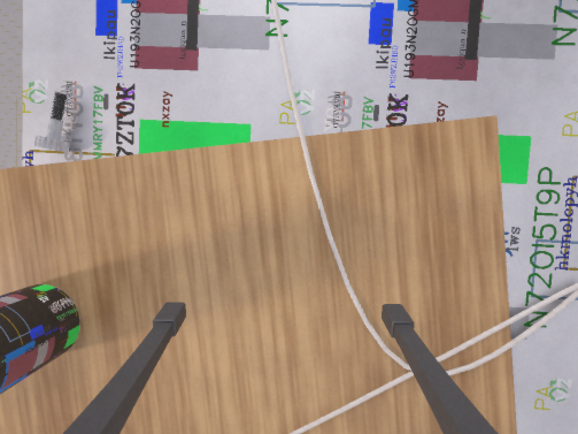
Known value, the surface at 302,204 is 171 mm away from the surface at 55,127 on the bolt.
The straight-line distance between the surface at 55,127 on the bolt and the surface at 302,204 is 171 mm.
